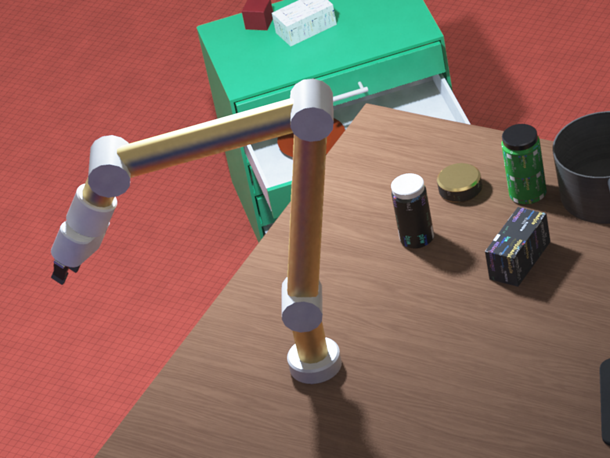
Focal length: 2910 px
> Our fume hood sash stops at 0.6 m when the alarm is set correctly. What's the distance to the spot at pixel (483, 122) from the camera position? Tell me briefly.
In camera coordinates, the spot at pixel (483, 122) has a depth of 7.17 m.
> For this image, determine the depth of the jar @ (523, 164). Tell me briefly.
Seen from the camera, the jar @ (523, 164) lies at a depth of 5.49 m.
